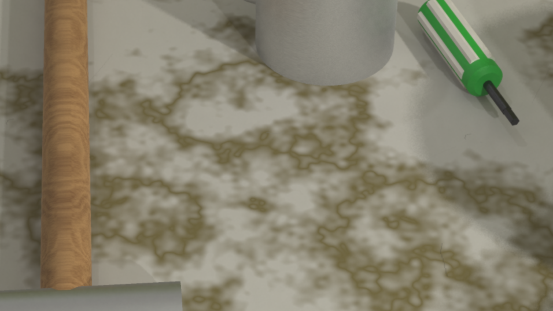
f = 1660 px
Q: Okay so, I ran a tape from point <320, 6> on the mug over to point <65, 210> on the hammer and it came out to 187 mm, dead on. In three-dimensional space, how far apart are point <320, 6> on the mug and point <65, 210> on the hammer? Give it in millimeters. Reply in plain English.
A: The 3D distance between point <320, 6> on the mug and point <65, 210> on the hammer comes to 187 mm.
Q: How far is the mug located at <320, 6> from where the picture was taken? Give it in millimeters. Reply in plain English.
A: The distance between the lens and the mug located at <320, 6> is 904 mm.
